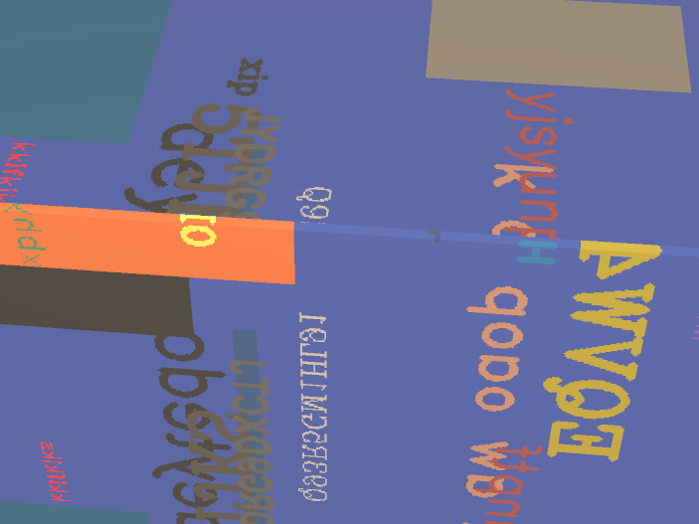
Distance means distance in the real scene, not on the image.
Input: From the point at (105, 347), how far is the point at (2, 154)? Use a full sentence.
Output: A string stretched from the point at (105, 347) to the point at (2, 154) would measure 1.2 in.
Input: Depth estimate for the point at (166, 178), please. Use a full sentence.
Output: Seen from the camera, the point at (166, 178) lies at a depth of 7.8 in.
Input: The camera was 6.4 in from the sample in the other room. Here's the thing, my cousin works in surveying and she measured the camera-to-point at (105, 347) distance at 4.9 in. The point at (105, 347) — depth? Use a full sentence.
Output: The range from the camera to the point at (105, 347) is 4.9 in.
